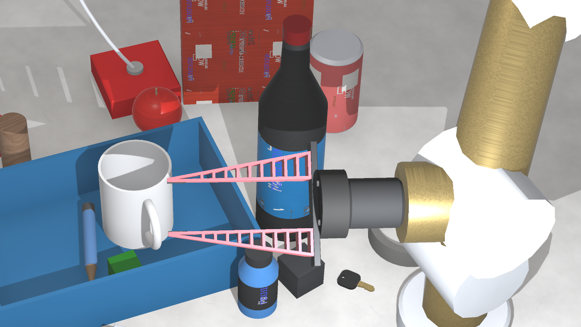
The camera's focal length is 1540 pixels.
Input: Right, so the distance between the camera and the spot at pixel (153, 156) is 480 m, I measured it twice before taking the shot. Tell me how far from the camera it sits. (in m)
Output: 480 m can't be right. It looks like about 1.77 m.
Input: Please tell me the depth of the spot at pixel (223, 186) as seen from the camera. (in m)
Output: I'd say 1.79 m.
